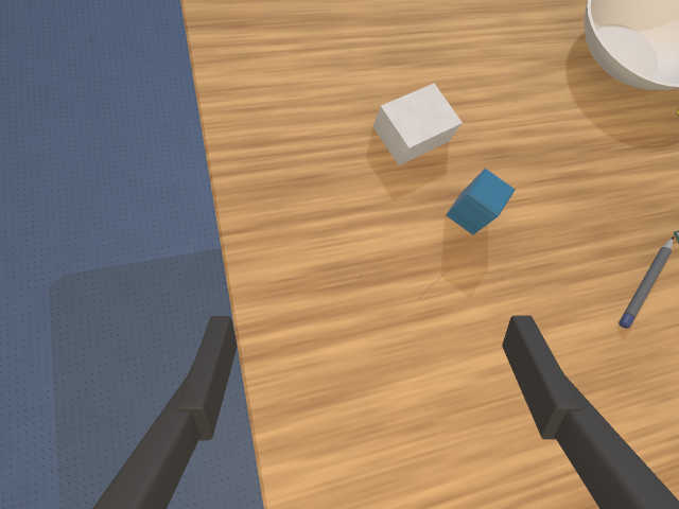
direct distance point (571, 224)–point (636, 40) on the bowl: 20.9 centimeters
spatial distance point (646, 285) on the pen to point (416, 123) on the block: 20.6 centimeters
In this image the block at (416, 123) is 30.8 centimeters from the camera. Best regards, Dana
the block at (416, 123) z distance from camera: 30.8 centimeters
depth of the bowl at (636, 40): 40.2 centimeters
